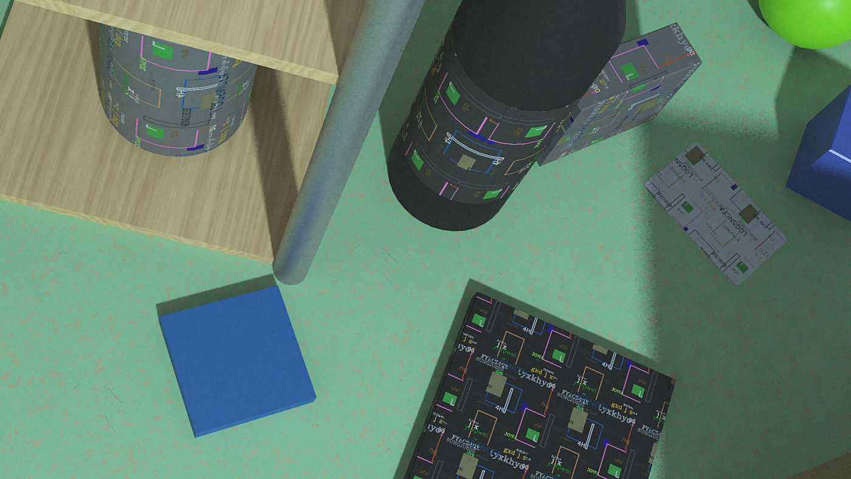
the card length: 86 mm
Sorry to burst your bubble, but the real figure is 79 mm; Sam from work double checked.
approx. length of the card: 79 mm
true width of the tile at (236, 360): 62 mm
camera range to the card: 717 mm
